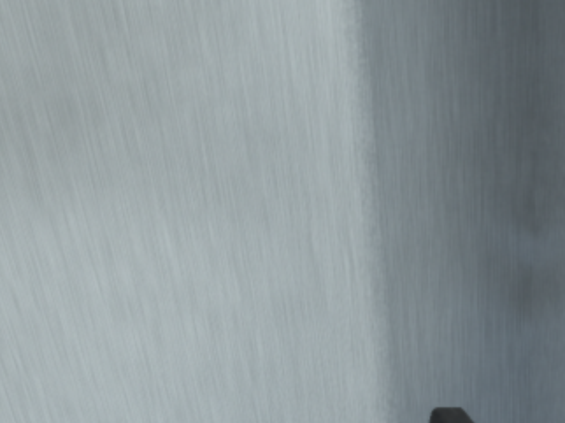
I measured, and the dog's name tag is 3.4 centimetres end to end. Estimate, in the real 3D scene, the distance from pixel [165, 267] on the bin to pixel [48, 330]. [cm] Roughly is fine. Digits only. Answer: 4
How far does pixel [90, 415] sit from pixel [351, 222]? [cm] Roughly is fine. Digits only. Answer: 11
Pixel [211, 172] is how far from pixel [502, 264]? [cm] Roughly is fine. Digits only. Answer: 10
